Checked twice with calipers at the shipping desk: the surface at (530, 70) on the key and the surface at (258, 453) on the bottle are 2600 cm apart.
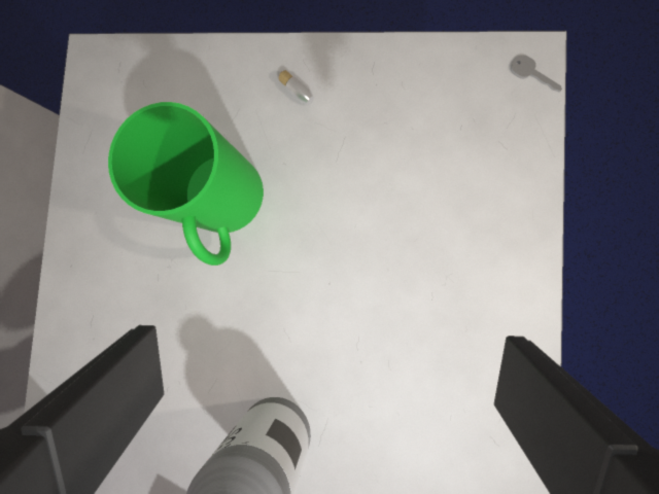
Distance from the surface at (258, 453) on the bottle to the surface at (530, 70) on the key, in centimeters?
2600 cm can't be right. It looks like about 40.9 cm.

